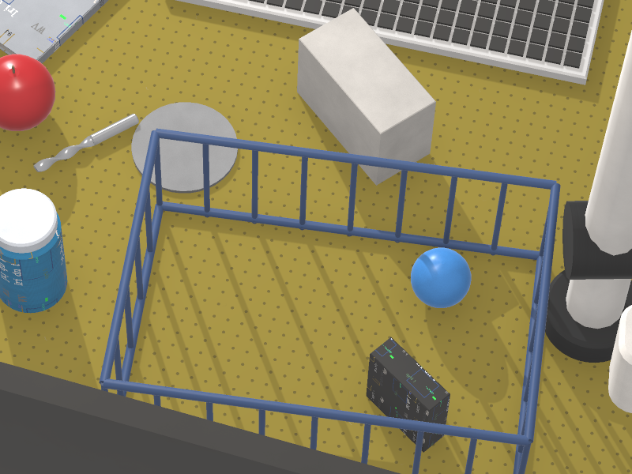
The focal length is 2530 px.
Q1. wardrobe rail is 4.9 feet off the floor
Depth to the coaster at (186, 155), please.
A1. 8.1 feet

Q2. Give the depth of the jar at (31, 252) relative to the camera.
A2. 7.5 feet

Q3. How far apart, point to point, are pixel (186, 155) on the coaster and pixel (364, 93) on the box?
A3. 0.6 feet

